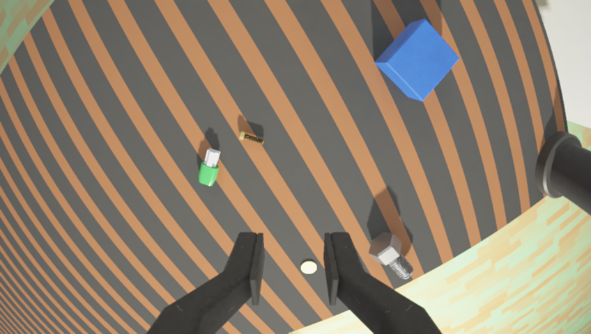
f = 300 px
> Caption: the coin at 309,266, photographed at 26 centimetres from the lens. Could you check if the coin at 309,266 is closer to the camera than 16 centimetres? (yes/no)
no
